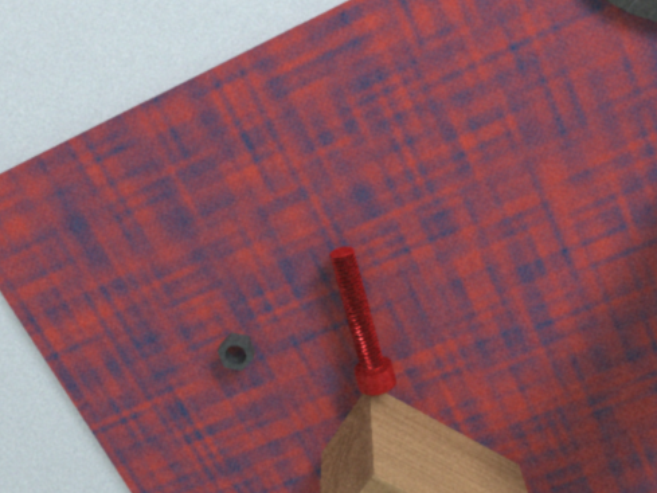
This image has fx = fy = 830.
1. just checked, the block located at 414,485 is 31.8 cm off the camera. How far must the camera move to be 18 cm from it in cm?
13.8 cm.
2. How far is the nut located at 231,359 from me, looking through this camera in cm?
Around 36.3 cm.
